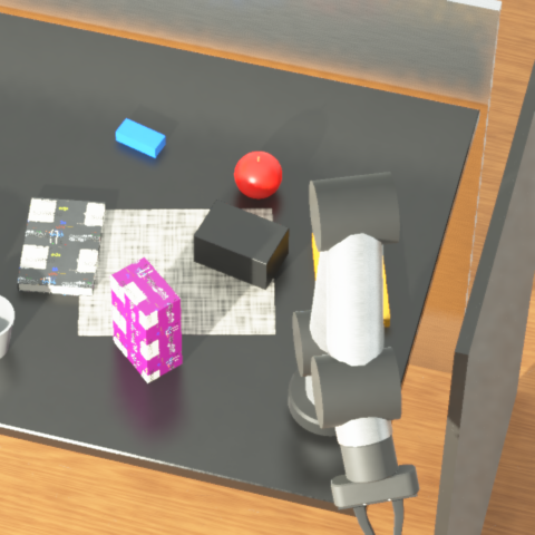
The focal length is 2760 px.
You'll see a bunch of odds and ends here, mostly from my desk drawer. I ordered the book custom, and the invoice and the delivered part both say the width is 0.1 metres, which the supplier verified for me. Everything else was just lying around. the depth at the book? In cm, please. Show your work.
Real size = 10.0 cm (from the question)
Opposite edges: (24, 241), (98, 252)
Apparent size = √((98 − 24)² + (252 − 241)²) = 75 px
Depth = focal length × real size / apparent size = 2760 × 10.0 / 75 = 368.0 cm
